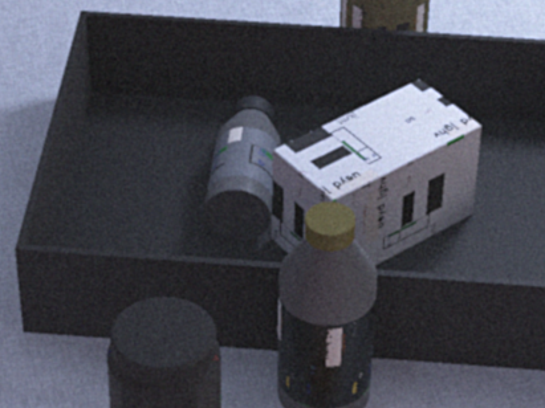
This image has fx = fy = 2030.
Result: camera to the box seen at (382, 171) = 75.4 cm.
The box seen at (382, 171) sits 75.4 cm from the camera.
